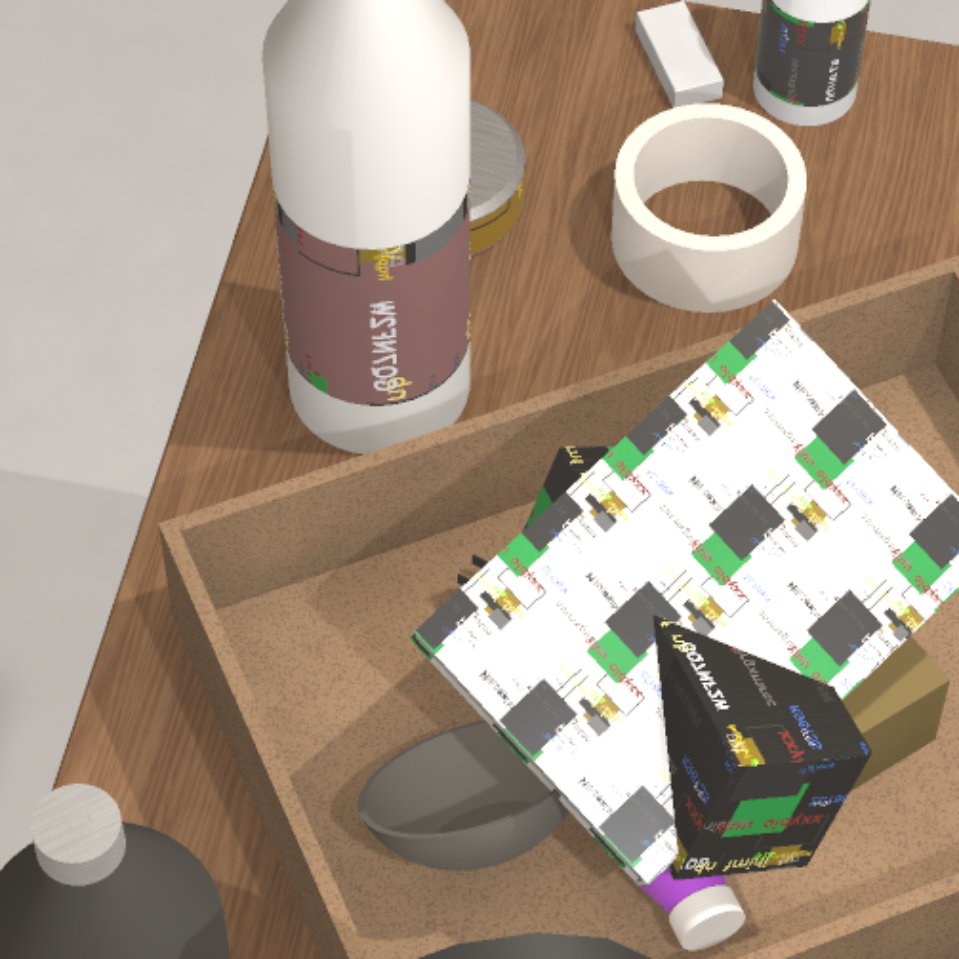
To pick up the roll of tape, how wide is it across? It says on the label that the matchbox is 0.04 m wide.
Roughly 0.09 m.
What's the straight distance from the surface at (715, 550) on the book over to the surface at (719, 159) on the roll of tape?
Roughly 0.34 m.
